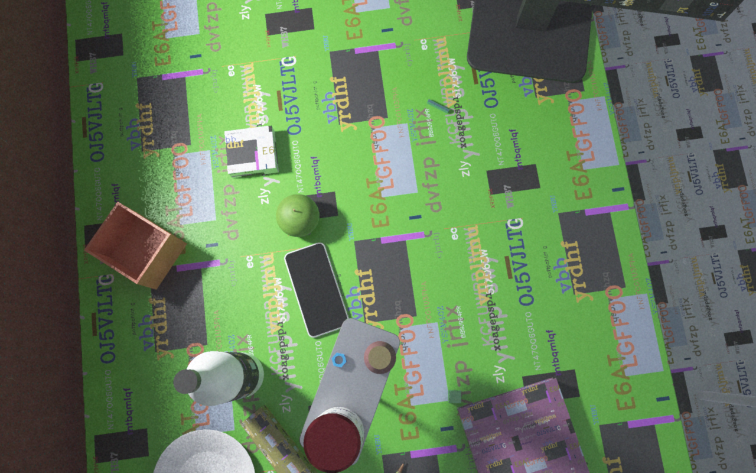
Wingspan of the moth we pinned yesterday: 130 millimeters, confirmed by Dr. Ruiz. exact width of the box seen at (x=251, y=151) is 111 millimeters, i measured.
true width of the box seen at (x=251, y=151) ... 111 millimeters.
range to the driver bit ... 1463 millimeters.
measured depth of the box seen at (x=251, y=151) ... 1423 millimeters.
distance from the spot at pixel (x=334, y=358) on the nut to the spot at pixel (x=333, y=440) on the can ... 180 millimeters.
